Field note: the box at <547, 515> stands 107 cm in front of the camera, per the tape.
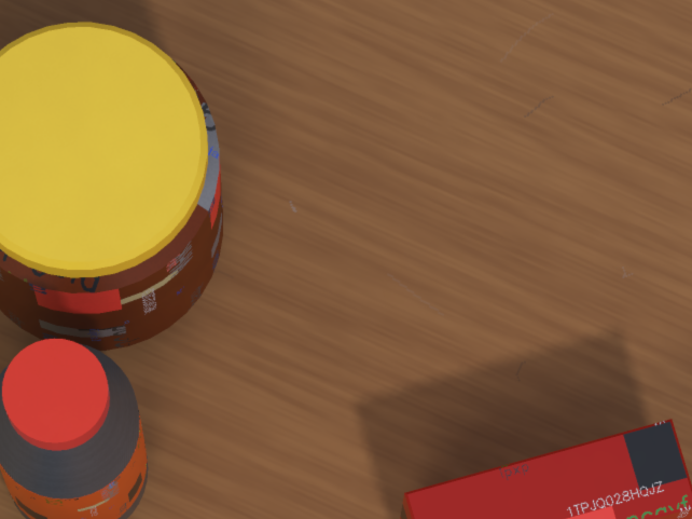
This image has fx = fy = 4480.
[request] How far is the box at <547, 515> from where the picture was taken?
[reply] 107 cm.
